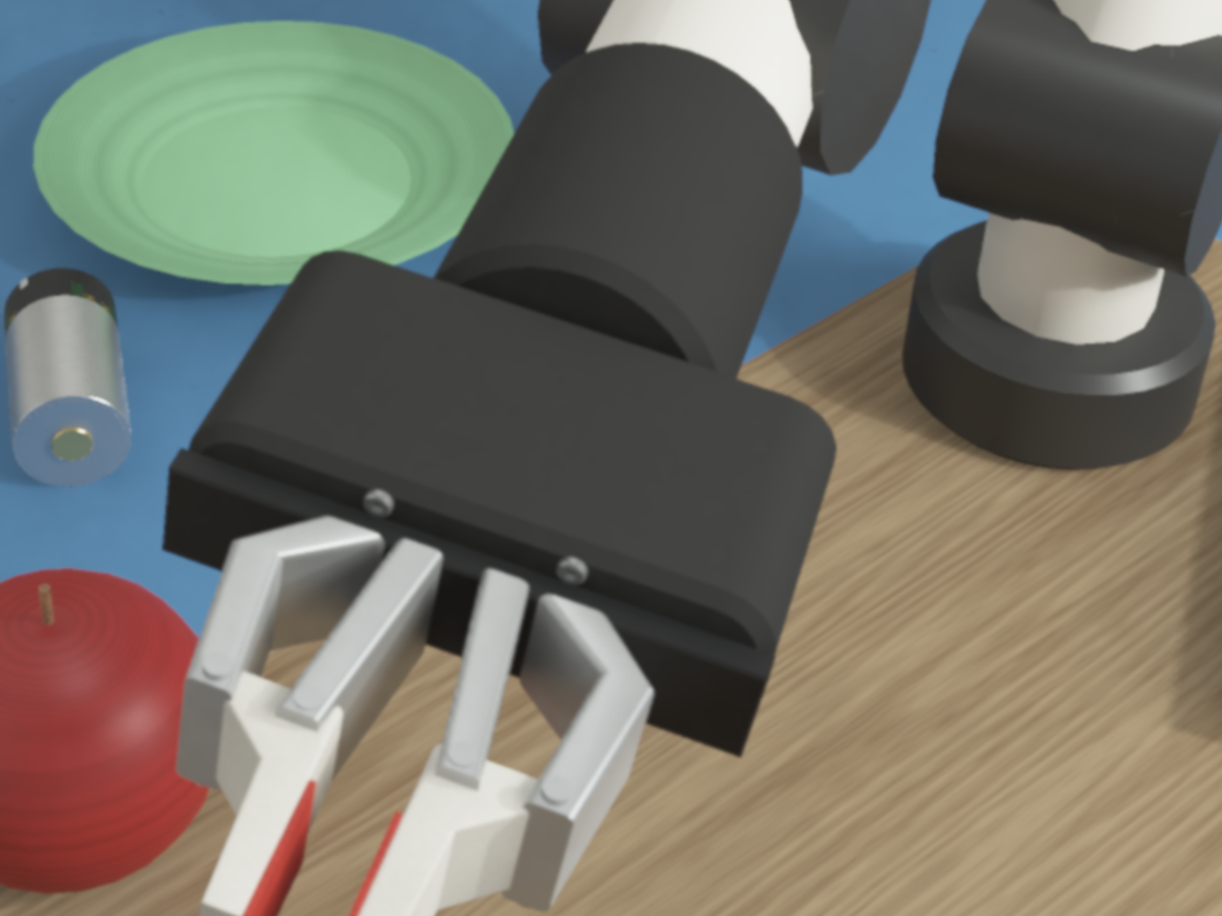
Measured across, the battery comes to 31 millimeters.
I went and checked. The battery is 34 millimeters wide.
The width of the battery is 34 millimeters.
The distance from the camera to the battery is 694 millimeters.
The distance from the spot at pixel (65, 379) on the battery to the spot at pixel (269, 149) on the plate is 184 millimeters.
